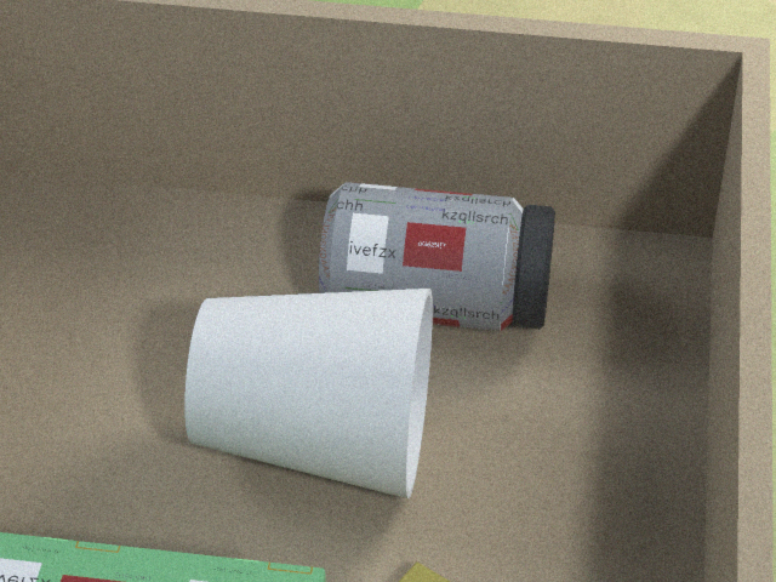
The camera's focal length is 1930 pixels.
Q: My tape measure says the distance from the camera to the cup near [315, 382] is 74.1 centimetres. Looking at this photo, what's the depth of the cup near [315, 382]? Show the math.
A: Distance from the camera = 74.1 cm (given)
No estimate is needed, so the answer is 74.1 cm.
